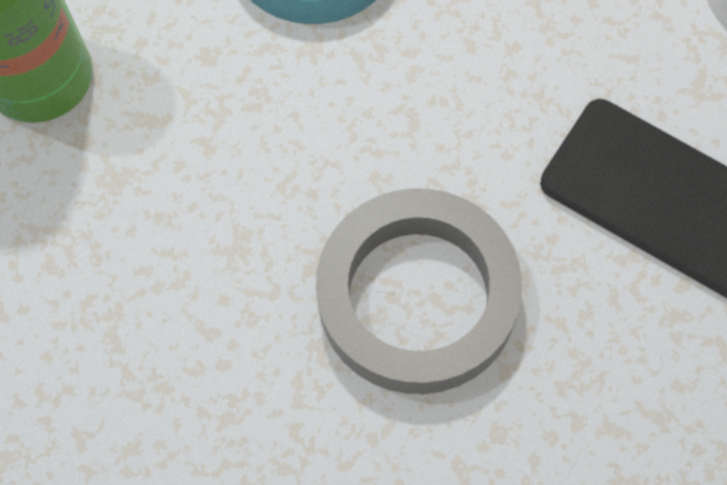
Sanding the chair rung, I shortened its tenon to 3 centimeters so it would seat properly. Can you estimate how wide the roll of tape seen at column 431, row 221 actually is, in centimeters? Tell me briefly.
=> Edge to edge, the roll of tape seen at column 431, row 221 spans 10.9 centimeters.
